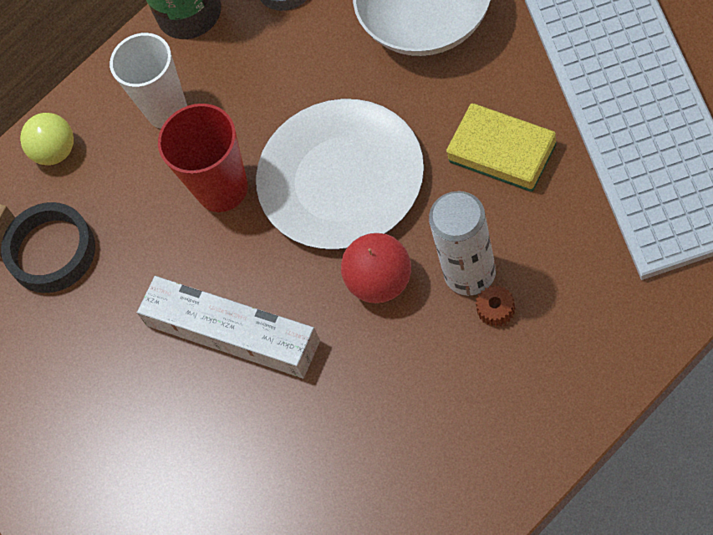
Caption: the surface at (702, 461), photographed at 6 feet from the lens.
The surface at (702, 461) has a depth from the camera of 6 feet.
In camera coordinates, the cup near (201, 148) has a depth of 4 feet.
